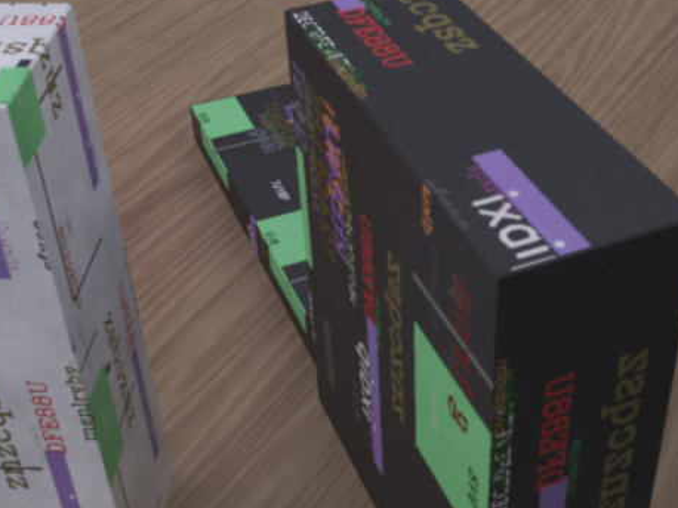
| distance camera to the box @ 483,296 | 285 mm |
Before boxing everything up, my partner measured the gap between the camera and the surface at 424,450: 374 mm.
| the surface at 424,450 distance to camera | 374 mm |
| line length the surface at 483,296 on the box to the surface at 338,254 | 134 mm |
